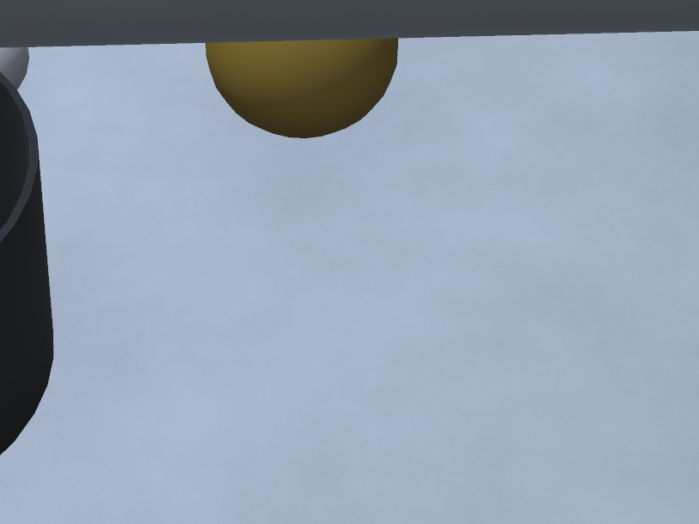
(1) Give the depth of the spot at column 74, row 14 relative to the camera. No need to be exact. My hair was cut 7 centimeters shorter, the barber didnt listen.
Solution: 35 centimeters
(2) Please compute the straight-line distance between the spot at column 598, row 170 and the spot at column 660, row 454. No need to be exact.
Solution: 15 centimeters
